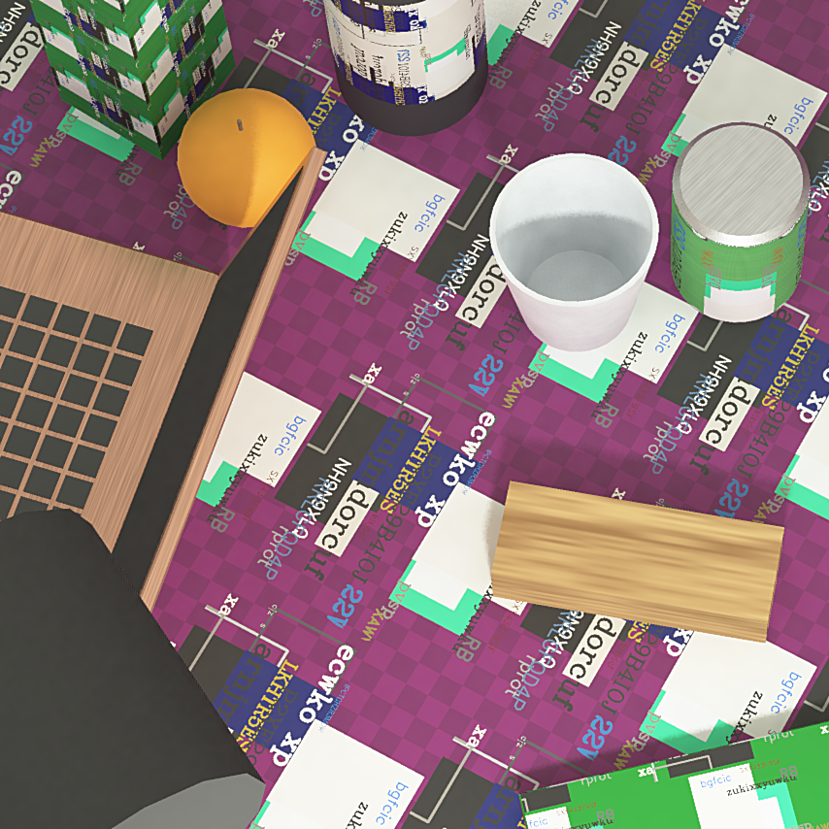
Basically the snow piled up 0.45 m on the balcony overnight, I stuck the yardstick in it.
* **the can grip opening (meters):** 0.07
